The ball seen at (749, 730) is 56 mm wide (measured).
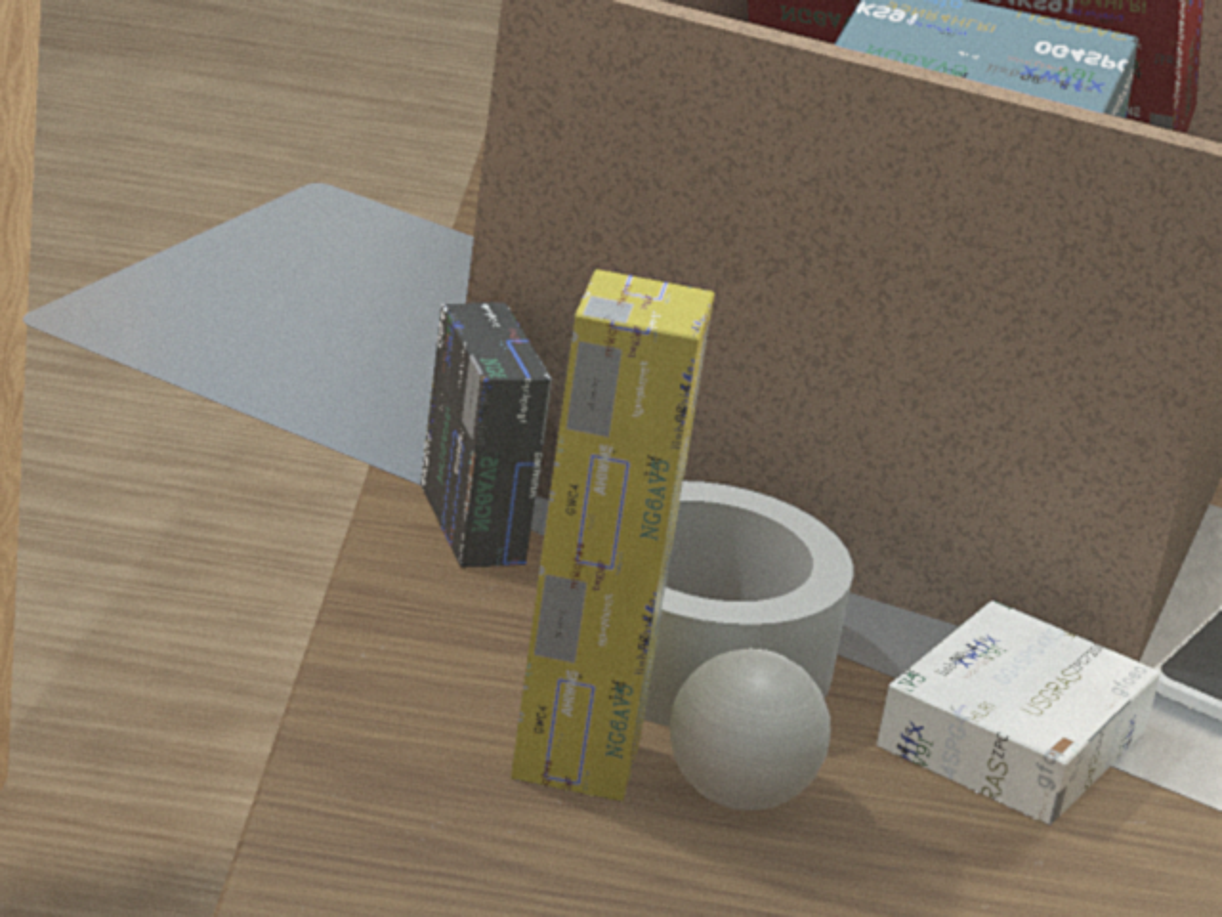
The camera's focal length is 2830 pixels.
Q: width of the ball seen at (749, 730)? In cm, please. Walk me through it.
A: Real size ≈ 5.6 cm (your figure)
There's nothing to calculate: the width is 5.6 cm.
